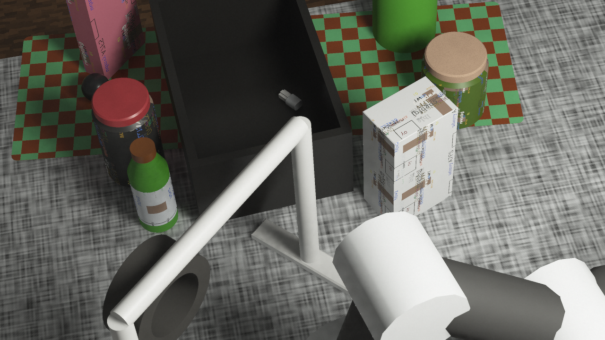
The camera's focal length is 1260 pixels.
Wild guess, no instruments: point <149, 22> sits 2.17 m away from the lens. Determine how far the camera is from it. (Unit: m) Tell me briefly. Point <149, 22> sits about 2.93 m away.
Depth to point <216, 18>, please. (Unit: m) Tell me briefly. Close to 1.73 m.
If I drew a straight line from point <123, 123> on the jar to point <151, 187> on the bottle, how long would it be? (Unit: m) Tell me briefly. I'd say 0.09 m.
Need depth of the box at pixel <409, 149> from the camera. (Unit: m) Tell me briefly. Estimated at 1.47 m.
